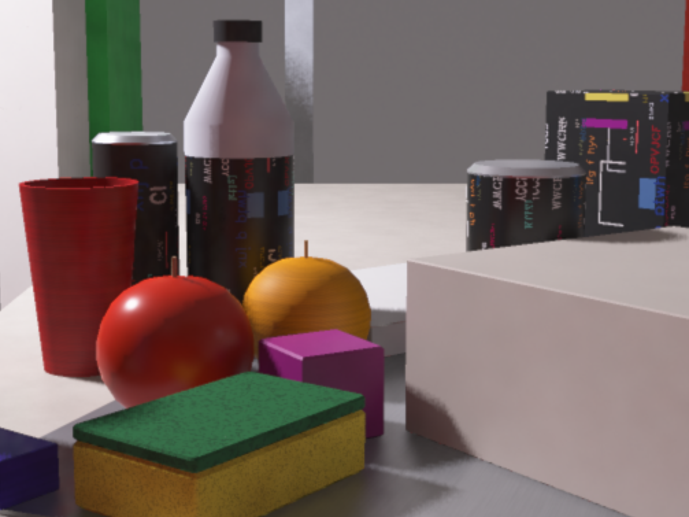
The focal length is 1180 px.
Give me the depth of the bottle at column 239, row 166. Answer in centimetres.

The depth is 70.6 centimeters.

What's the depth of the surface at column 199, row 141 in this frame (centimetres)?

I'd say 71.2 centimeters.

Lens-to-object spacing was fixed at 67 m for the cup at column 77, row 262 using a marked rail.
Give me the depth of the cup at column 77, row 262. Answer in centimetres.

Roughly 66.6 centimeters. The 67 m figure must have the wrong number or unit.

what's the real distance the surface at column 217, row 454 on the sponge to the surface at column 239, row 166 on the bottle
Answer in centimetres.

Straight line: 29.6 centimeters.

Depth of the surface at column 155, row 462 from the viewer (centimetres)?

The depth is 44.6 centimeters.

